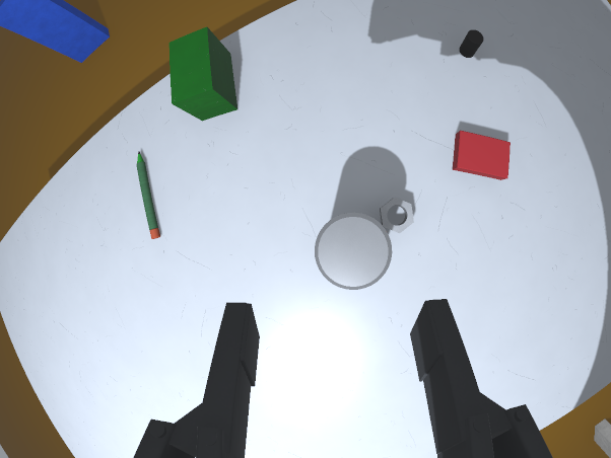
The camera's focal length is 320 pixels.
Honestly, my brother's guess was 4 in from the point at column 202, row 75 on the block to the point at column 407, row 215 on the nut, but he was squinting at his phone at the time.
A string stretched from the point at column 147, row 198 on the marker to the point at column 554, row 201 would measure 23.4 in.
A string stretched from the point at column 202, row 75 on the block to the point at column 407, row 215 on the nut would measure 11.8 in.
